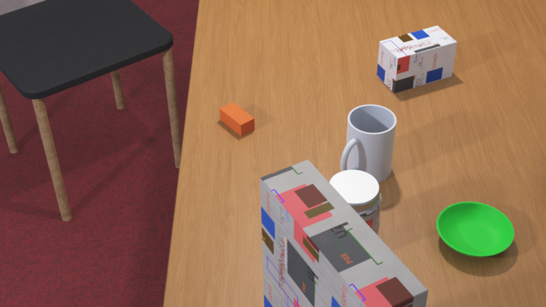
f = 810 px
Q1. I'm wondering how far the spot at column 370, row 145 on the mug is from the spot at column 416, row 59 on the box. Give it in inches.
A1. 10.9 in.

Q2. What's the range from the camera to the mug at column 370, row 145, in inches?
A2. 48.4 in.

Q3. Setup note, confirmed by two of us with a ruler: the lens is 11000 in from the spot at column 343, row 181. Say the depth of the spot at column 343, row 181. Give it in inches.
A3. 11000 in can't be right. It looks like about 43.9 in.

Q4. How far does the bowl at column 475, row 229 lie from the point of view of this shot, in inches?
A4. 47 in.

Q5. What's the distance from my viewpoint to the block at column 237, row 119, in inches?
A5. 53.9 in.

